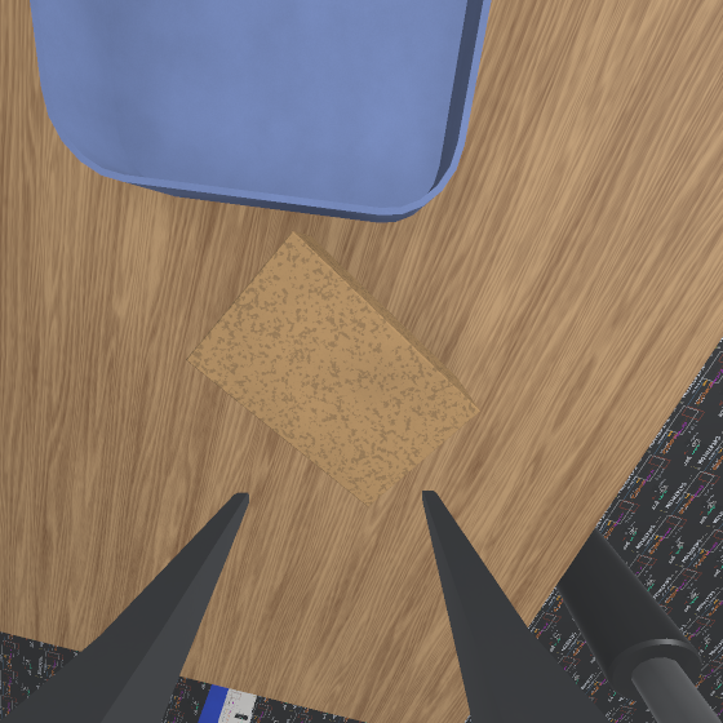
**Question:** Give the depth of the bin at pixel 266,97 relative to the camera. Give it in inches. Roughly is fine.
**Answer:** 9 inches

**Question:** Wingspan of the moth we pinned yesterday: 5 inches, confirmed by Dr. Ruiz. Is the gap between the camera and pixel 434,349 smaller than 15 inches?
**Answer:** yes

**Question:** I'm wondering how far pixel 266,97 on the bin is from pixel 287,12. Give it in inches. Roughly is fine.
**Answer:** 2 inches

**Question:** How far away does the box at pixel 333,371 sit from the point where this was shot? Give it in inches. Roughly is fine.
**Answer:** 8 inches

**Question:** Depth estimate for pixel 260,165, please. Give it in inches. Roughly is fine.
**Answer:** 9 inches

